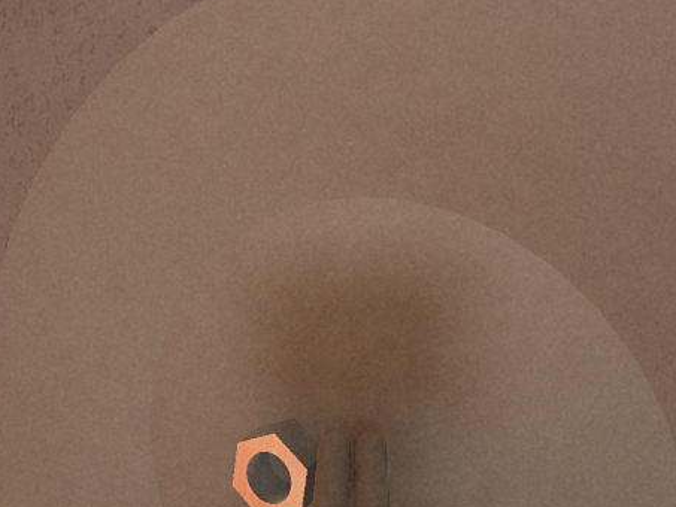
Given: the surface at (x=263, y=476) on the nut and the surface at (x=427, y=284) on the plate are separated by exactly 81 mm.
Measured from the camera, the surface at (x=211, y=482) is 172 mm away.
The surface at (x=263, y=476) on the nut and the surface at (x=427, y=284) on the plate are 81 mm apart.
